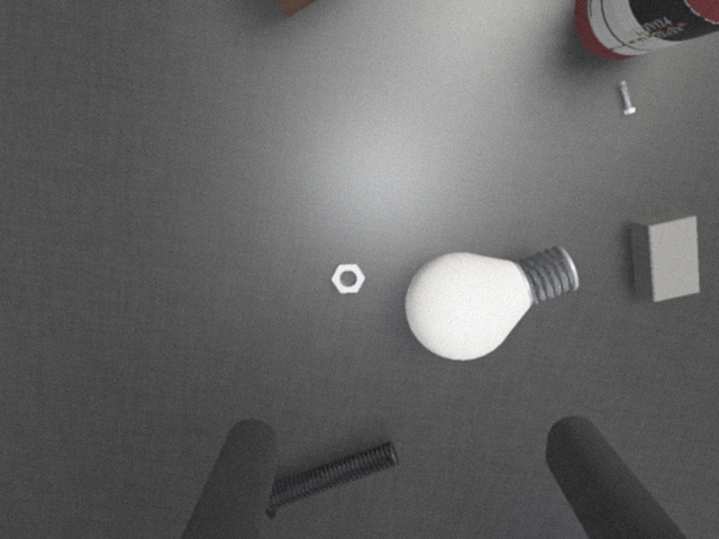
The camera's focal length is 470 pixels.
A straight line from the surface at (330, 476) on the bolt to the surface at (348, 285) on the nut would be 121 mm long.
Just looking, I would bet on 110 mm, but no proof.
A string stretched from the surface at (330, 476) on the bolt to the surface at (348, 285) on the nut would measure 121 mm.
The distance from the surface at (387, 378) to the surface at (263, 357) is 78 mm.
